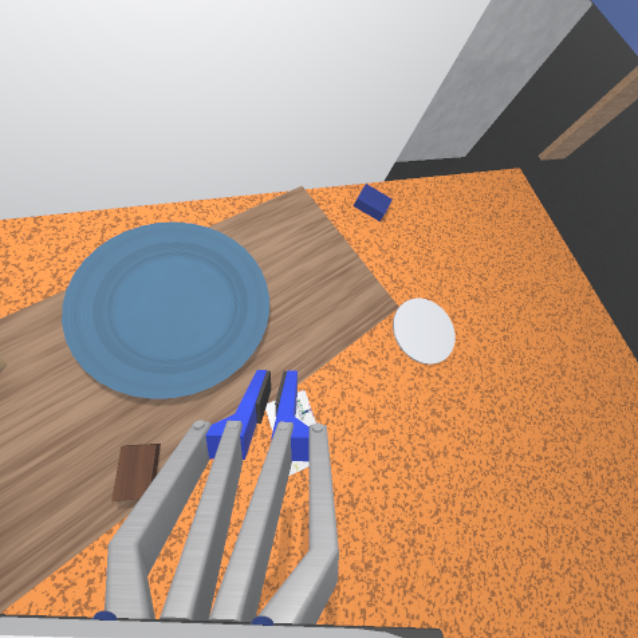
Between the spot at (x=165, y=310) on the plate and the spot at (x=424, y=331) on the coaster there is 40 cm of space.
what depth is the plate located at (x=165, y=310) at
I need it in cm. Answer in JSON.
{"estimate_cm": 43.3}
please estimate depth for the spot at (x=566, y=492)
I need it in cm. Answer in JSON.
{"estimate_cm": 49.3}
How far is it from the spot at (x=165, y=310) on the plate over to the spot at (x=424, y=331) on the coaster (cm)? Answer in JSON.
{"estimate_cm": 40}
